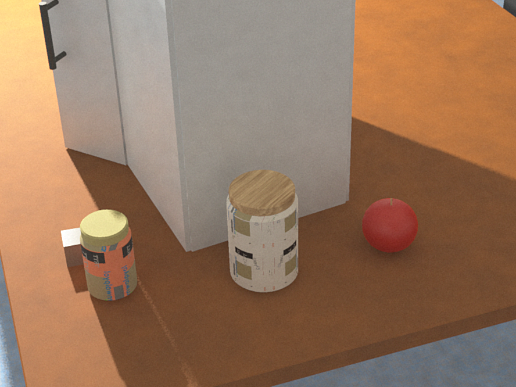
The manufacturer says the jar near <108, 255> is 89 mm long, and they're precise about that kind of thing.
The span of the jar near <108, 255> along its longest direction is 89 mm.
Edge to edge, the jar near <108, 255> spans 48 mm.
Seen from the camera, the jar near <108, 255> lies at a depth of 917 mm.
